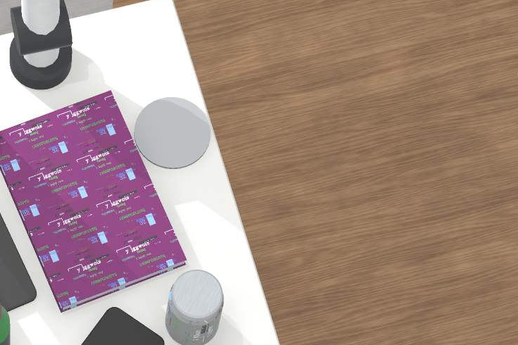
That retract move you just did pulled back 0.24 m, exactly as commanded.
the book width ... 0.15 m
